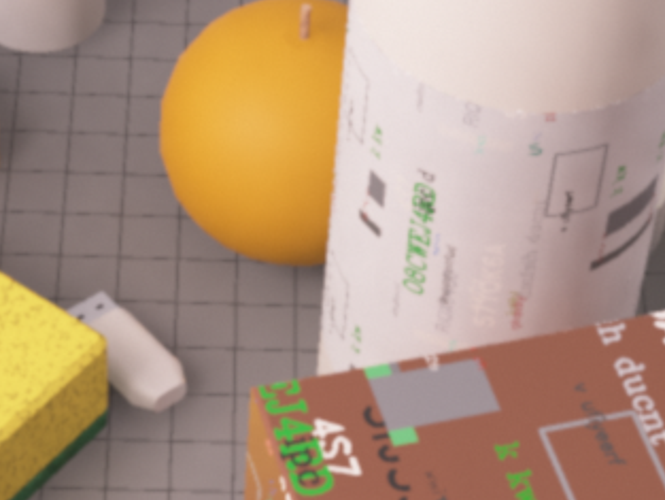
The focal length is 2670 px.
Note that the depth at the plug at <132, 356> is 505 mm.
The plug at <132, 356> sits 505 mm from the camera.
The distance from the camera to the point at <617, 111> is 412 mm.
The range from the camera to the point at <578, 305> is 445 mm.
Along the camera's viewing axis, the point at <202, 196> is 510 mm out.
